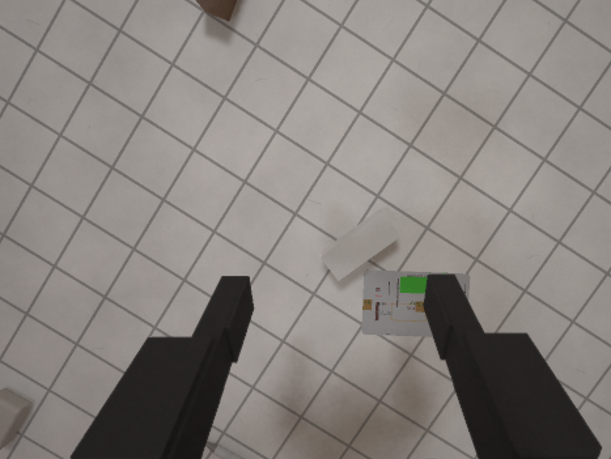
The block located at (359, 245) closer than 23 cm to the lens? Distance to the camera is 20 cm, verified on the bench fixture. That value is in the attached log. yep
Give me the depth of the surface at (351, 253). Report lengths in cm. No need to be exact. roughly 20 cm
